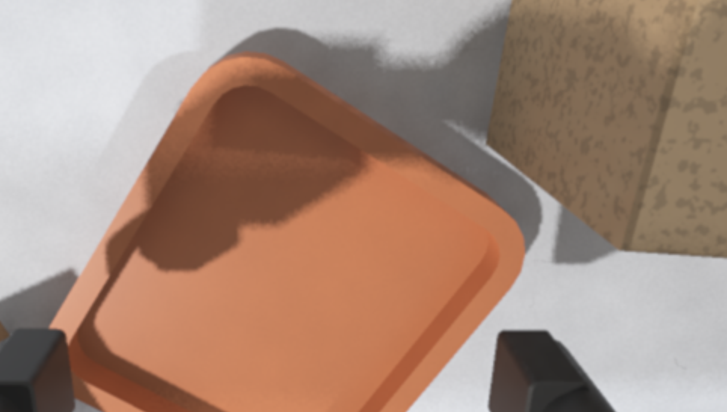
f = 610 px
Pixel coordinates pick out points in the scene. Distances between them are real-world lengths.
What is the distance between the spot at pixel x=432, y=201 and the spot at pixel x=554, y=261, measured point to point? 3.8cm
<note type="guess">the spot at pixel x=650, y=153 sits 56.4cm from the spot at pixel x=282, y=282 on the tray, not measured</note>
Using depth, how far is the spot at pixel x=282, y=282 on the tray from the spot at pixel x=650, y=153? 9.4cm
